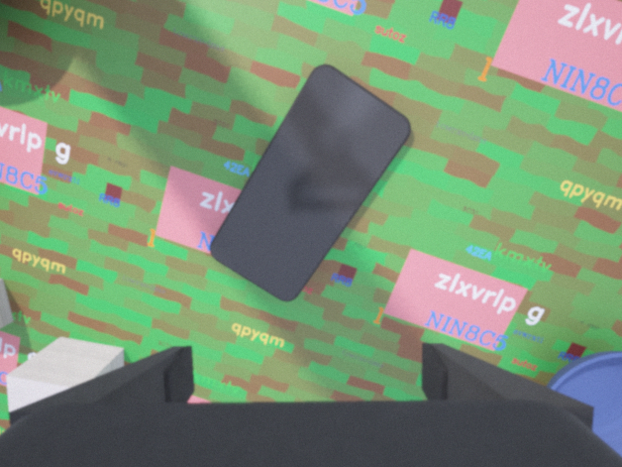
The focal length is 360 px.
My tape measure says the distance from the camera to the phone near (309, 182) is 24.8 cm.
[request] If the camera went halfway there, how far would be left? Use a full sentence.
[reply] Going by the figure you gave, it's 12.4 cm.
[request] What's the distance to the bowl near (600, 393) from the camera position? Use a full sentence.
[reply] The z-distance from the camera to the bowl near (600, 393) is 27.8 cm.
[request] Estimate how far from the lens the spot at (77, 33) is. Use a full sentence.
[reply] The distance between the lens and the spot at (77, 33) is 24.2 cm.
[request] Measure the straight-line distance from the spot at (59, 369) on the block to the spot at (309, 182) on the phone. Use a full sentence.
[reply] A string stretched from the spot at (59, 369) on the block to the spot at (309, 182) on the phone would measure 23.5 cm.
